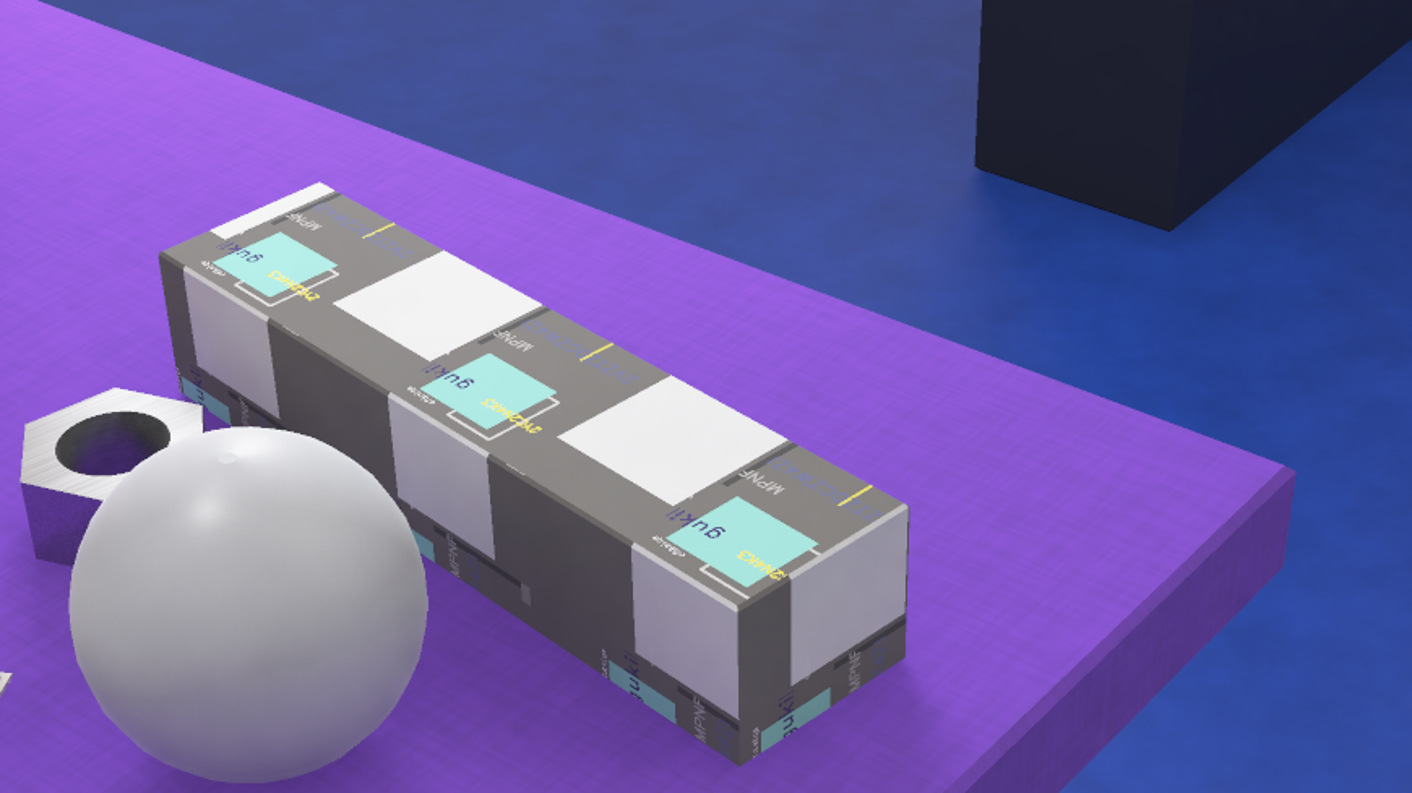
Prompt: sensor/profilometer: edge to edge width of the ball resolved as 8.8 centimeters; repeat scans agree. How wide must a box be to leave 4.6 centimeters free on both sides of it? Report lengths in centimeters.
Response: 18 centimeters

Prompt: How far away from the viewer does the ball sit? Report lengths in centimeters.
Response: 62 centimeters

